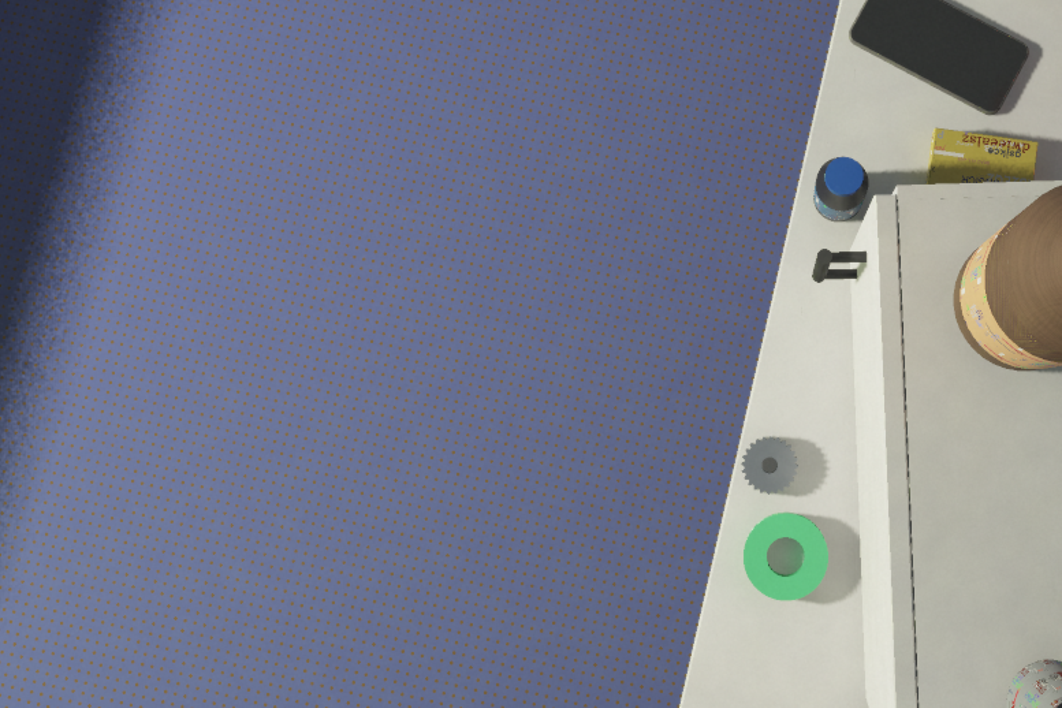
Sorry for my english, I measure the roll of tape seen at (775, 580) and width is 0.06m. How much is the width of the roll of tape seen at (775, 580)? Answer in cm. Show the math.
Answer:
Physical size = 6.0 cm (as stated)
So the width is 6.0 cm.
